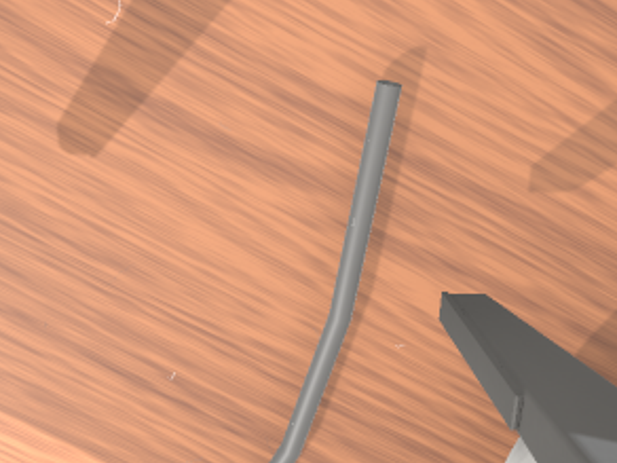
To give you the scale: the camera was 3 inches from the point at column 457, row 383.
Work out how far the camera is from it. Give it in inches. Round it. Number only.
3
